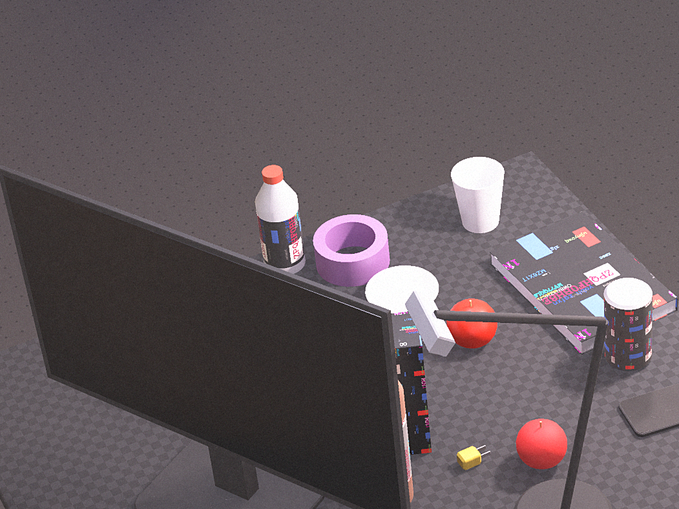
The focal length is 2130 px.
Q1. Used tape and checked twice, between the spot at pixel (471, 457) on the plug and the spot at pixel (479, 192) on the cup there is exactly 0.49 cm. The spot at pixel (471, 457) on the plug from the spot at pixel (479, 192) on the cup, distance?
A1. That 0.49 cm doesn't fit this picture. I'd estimate 0.49 m.

